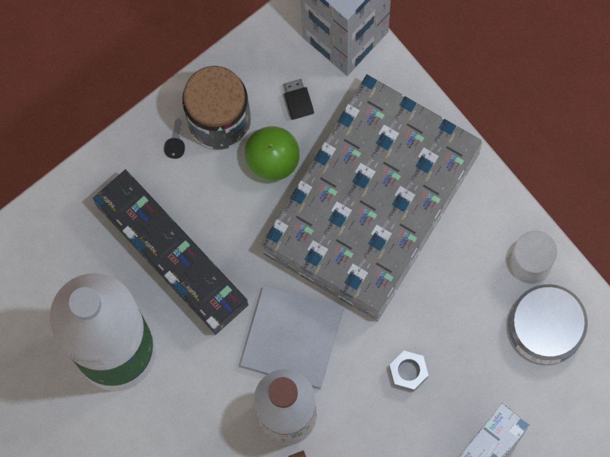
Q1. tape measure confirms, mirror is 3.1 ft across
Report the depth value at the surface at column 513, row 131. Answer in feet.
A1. about 11.1 ft

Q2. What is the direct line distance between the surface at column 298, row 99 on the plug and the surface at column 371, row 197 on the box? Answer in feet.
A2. about 0.5 ft

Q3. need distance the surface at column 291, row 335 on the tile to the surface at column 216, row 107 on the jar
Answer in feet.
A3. about 0.9 ft

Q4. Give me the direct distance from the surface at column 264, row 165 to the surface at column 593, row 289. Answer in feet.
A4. about 1.3 ft

